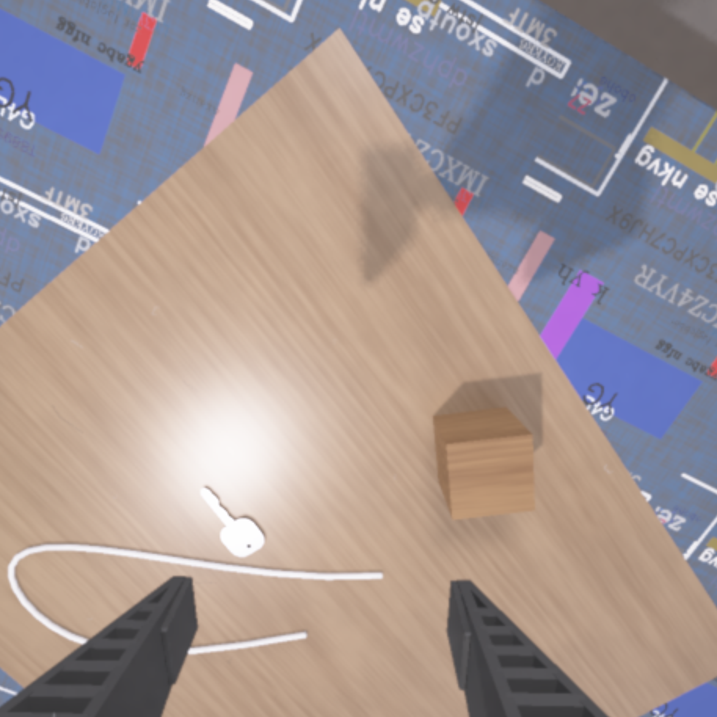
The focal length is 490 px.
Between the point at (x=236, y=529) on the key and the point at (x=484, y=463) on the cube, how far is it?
That's roughly 16.4 cm.
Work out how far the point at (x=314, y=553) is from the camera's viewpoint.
About 31.5 cm.
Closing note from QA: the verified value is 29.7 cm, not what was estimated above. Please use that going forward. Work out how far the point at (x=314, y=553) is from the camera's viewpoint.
The camera is 29.7 cm from the point at (x=314, y=553).
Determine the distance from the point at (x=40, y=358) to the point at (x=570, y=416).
Straight line: 30.1 cm.
